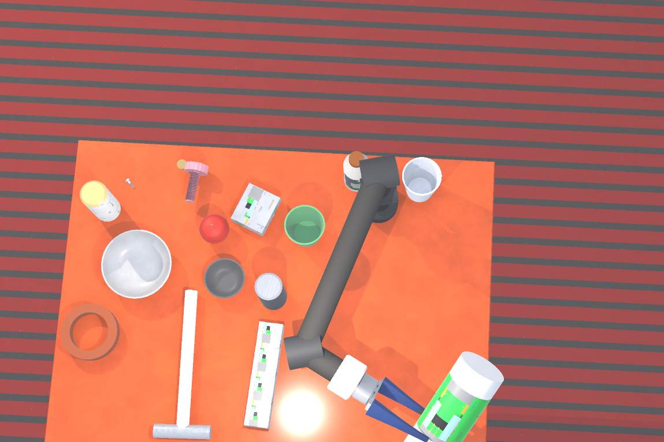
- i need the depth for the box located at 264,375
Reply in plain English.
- Measured from the camera, the box located at 264,375 is 2.24 meters away.
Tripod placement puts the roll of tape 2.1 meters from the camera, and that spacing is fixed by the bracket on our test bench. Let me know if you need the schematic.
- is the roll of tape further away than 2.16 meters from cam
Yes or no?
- no
